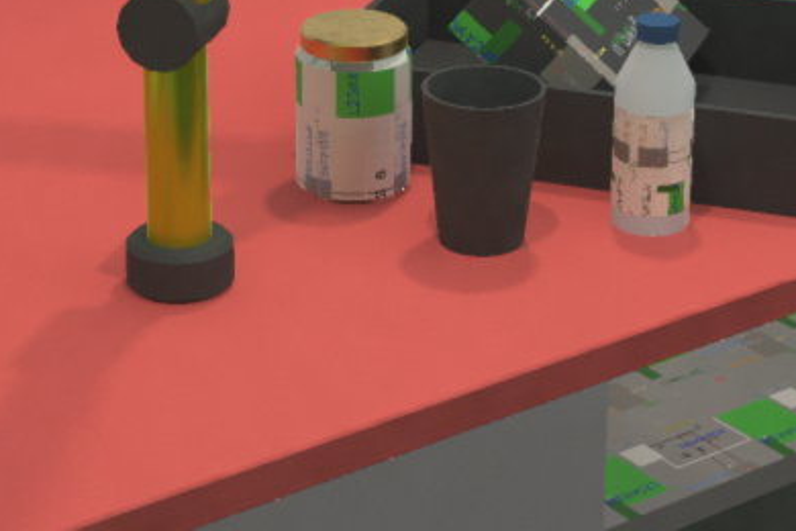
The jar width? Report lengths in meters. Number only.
0.08
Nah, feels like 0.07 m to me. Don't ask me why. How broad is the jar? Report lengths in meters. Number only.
0.08
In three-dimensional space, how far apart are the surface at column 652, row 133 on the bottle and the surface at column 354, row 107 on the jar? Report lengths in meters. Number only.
0.21
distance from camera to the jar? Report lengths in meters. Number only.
1.84
